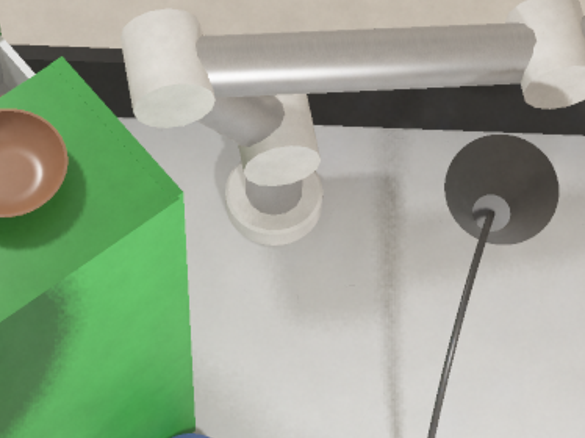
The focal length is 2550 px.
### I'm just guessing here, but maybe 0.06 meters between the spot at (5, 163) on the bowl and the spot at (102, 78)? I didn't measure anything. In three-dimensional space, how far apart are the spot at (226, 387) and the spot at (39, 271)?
0.6 meters

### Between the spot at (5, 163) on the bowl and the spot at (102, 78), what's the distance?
0.62 meters

